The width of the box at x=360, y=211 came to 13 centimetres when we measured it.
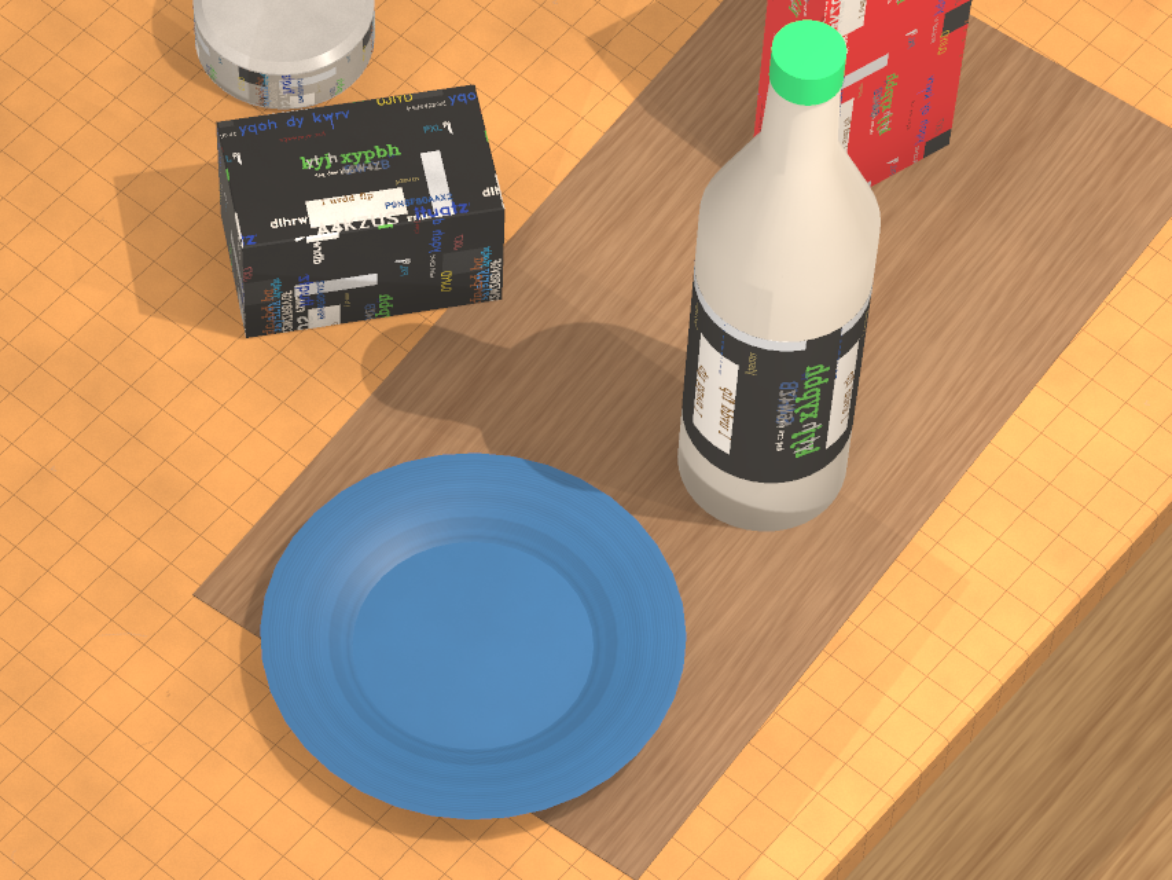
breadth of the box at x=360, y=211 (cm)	13
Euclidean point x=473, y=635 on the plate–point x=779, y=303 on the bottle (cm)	23
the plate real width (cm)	19
